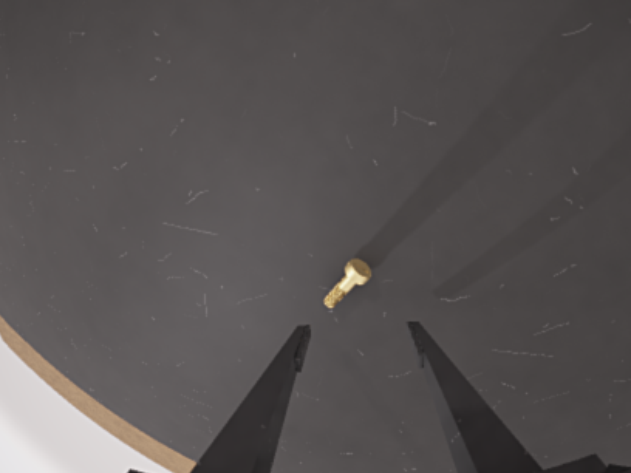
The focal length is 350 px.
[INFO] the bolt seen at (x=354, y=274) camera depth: 14.8 cm.
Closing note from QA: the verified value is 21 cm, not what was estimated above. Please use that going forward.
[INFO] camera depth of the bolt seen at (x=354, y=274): 21 cm.
